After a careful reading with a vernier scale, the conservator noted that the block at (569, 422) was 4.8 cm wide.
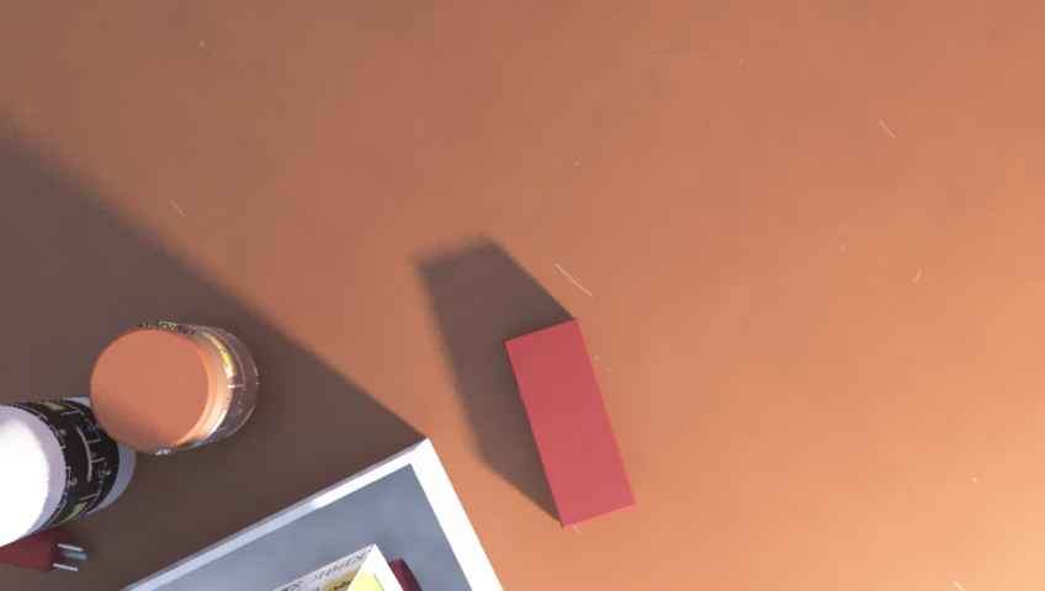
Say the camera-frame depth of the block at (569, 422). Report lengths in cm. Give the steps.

Actual size ≈ 4.8 cm, as given
Edges: (533, 434), (606, 411)
Size in pixels = √((606 − 533)² + (434 − 411)²) = 77 px
Focal length ≈ 1490 px
Depth = focal length × actual size ÷ size in pixels = 1490 × 4.8 ÷ 77 = 92.9 cm
